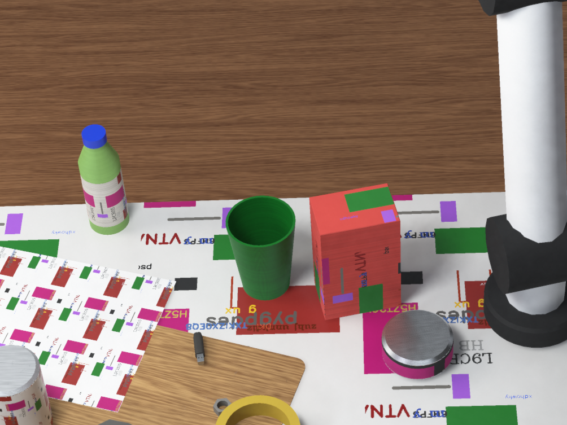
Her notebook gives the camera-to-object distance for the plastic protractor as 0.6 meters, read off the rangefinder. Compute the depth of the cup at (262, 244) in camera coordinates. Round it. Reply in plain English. 2.2 meters.
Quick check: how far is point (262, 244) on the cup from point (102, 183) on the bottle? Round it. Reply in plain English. Straight line: 0.2 meters.
